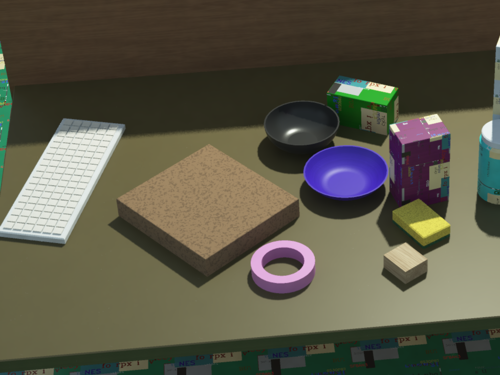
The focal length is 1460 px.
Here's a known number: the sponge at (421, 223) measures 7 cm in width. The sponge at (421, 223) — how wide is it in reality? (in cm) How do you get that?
Actual size: about 7.0 cm (given)
So the width is 7.0 cm.
